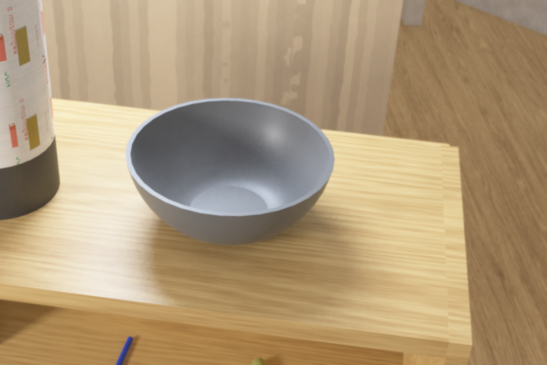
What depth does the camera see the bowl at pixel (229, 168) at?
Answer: 61.6 cm
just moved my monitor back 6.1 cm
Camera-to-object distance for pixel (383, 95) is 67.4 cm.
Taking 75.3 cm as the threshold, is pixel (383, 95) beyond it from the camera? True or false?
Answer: false
